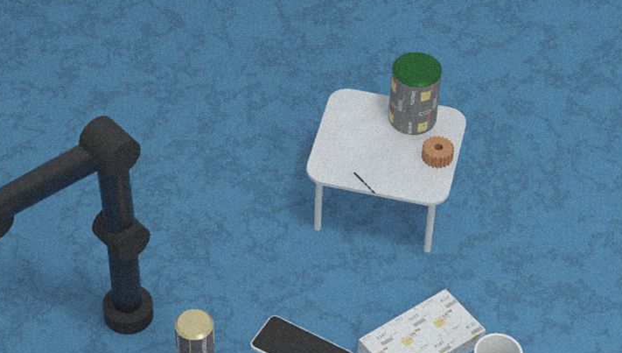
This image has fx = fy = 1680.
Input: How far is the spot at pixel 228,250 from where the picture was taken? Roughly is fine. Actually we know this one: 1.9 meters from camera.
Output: 1.9 meters
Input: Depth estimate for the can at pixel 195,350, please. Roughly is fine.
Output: Approx. 1.7 meters
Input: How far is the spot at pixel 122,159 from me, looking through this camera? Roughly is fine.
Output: Approx. 1.6 meters
